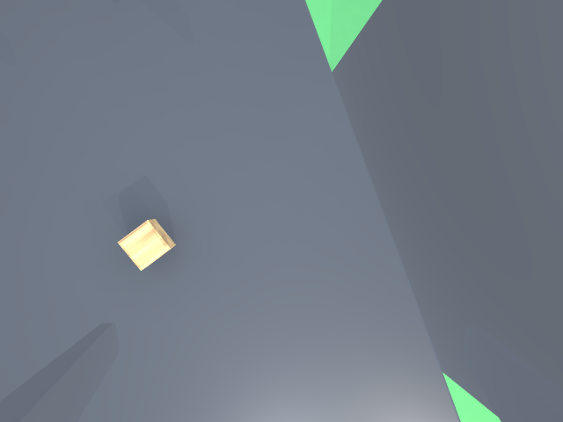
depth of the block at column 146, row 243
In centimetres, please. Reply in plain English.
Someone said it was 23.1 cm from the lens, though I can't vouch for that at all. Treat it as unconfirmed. The block at column 146, row 243 is at a depth of 19.9 centimeters.
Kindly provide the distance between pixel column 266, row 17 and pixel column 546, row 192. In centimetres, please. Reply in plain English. Going straight from pixel column 266, row 17 to pixel column 546, row 192 covers 43.3 centimeters.
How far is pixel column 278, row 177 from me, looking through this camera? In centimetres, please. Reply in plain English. The depth of pixel column 278, row 177 is 22.9 centimeters.
